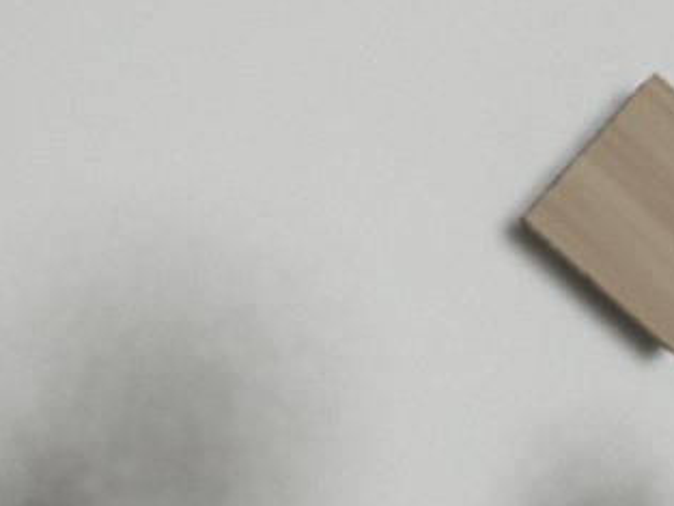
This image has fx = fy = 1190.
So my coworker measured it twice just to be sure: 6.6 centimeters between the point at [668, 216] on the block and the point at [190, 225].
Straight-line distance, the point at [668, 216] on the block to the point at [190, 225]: 6.6 centimeters.
